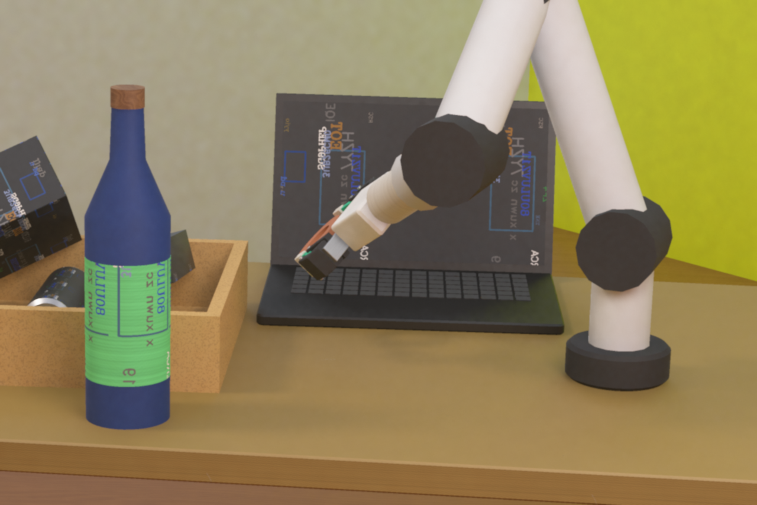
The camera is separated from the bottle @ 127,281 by 1.74 m.
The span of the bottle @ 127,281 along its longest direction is 0.31 m.
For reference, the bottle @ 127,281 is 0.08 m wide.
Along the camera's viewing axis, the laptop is 2.47 m out.
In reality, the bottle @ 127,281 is 0.08 m wide.
